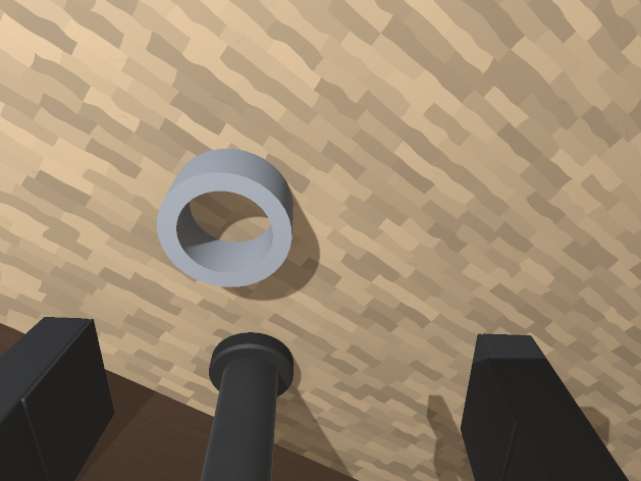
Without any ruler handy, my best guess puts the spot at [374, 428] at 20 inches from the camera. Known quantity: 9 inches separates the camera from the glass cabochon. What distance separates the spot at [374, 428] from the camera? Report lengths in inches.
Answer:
approx. 23 inches
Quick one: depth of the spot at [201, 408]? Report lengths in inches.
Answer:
approx. 21.9 inches
